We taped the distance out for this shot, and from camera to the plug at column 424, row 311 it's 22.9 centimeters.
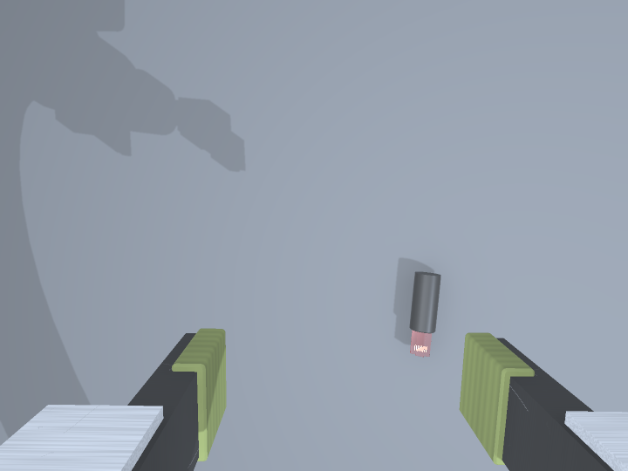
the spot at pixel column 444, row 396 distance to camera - 24 centimeters
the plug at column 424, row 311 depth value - 22.9 centimeters
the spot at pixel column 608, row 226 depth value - 21.2 centimeters
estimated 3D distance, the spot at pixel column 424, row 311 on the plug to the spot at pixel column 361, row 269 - 4.9 centimeters
